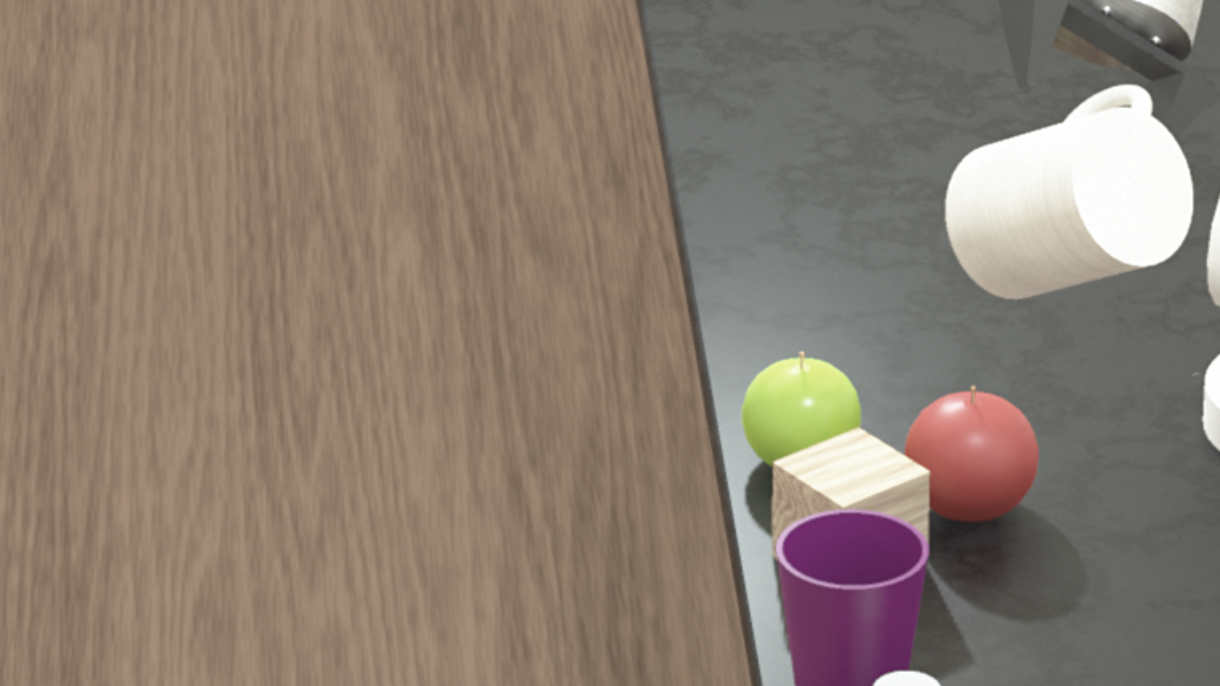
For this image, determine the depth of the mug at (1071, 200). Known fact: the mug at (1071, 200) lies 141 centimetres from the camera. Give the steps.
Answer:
Distance ≈ 141.0 cm (as stated)
Answer: 141.0 cm
